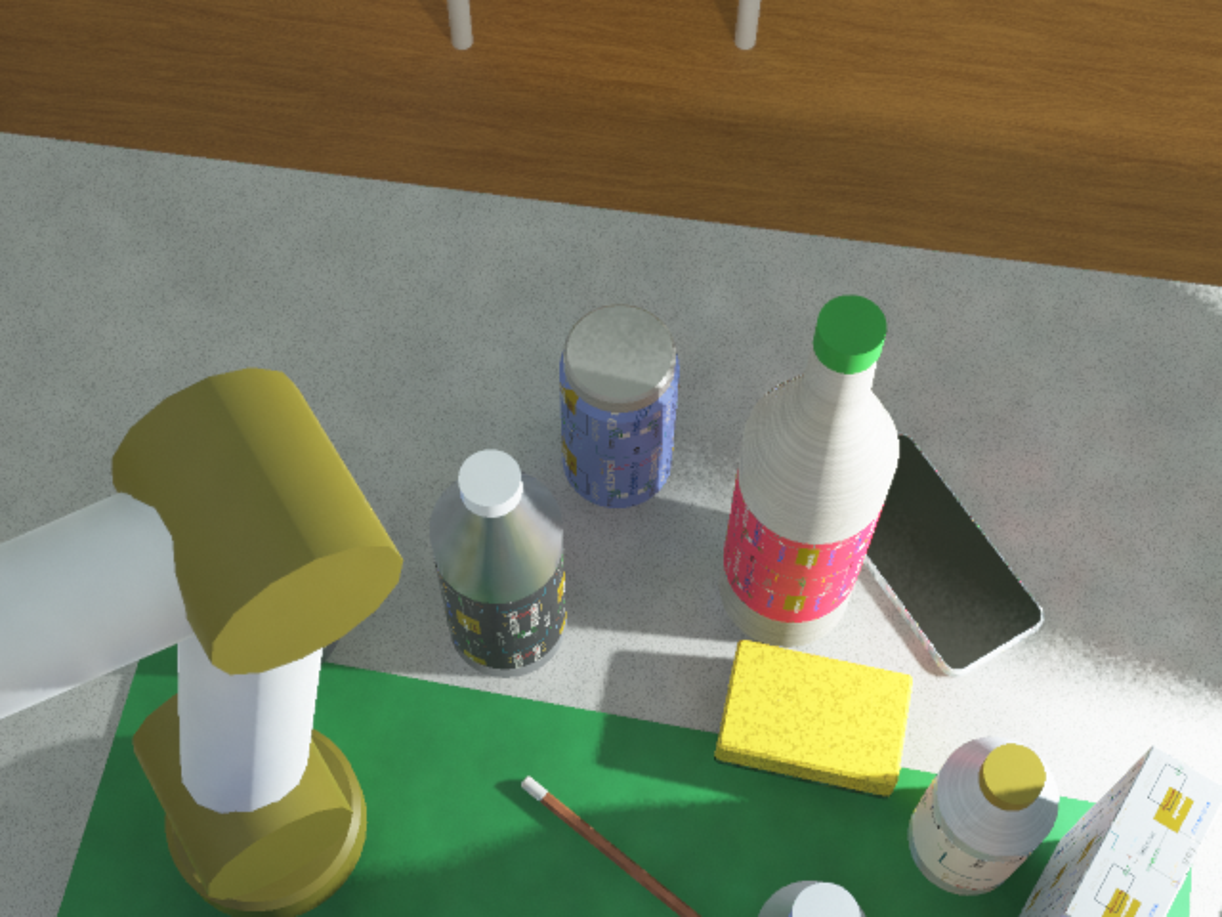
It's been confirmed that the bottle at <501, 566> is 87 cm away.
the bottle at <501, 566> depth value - 87 cm
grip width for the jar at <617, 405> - 6.1 cm
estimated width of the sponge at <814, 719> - 6.8 cm
